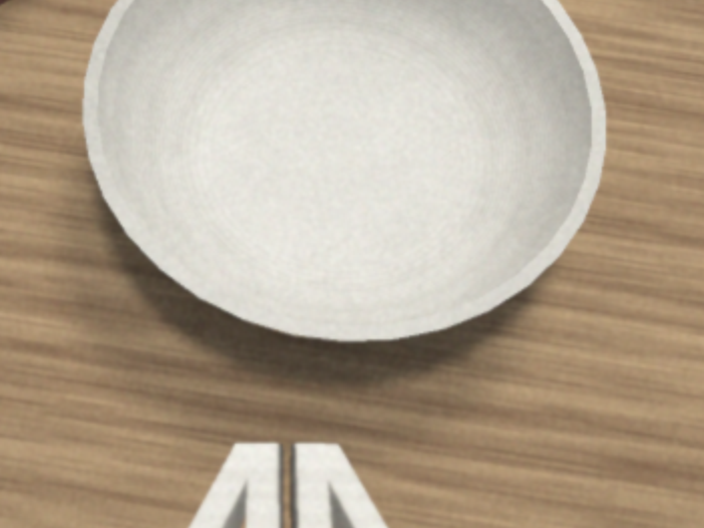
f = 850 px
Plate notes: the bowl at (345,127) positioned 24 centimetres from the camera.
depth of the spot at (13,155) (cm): 23.1
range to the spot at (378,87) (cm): 24.7
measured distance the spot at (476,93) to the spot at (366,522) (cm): 16.7
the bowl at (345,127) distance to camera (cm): 24
